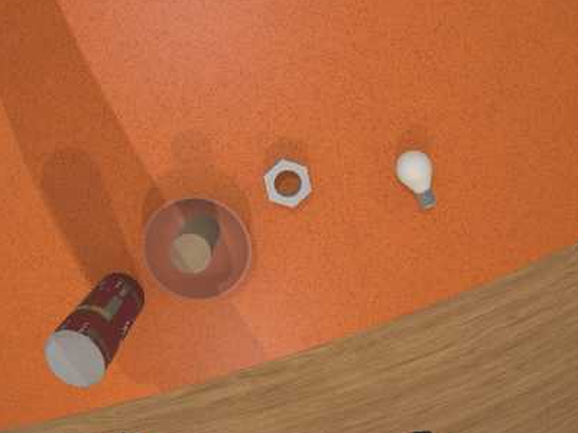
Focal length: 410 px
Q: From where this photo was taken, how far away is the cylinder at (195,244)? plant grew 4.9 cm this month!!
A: roughly 30.7 cm
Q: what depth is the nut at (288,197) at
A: roughly 36.4 cm
